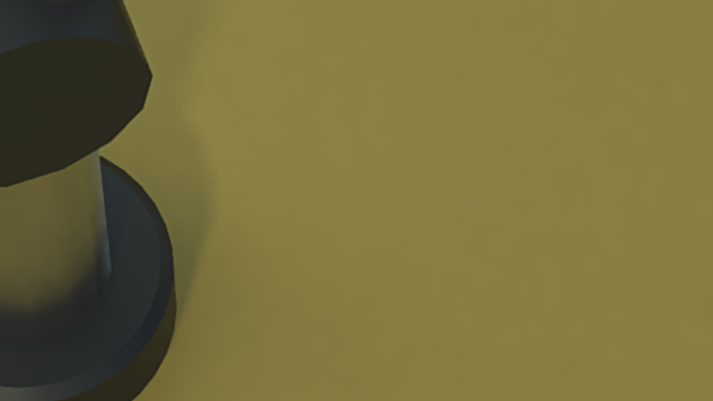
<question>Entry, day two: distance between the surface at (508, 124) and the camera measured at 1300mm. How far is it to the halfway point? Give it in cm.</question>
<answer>65 cm</answer>
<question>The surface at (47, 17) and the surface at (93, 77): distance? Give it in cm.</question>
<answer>3.1 cm</answer>
